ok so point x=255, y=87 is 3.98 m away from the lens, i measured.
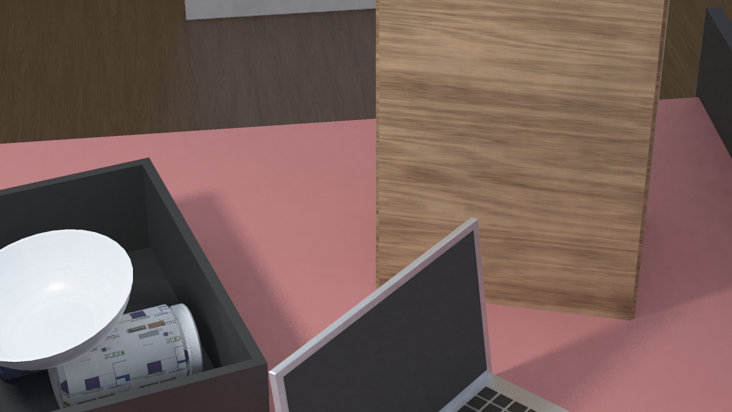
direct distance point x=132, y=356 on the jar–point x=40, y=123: 2.13 m.
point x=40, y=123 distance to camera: 3.86 m.
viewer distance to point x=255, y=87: 3.98 m.
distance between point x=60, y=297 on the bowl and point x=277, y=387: 0.35 m.
